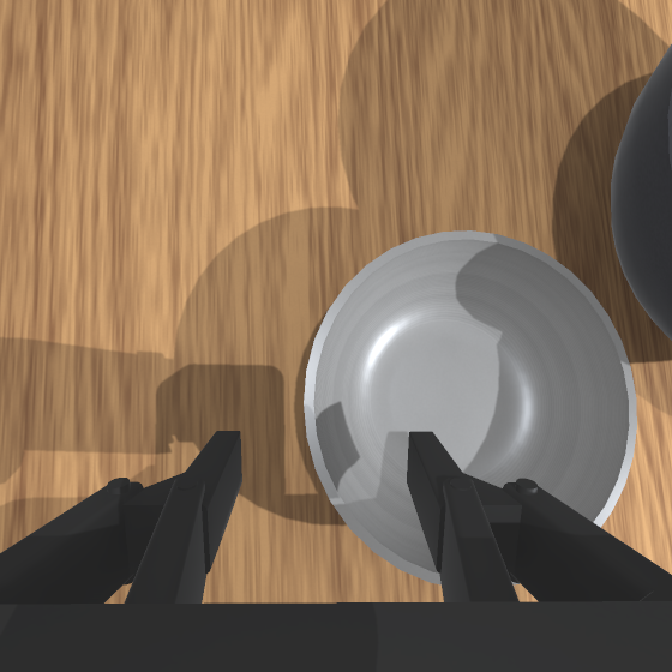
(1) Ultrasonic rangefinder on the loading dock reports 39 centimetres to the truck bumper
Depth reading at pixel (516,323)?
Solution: 16.6 centimetres
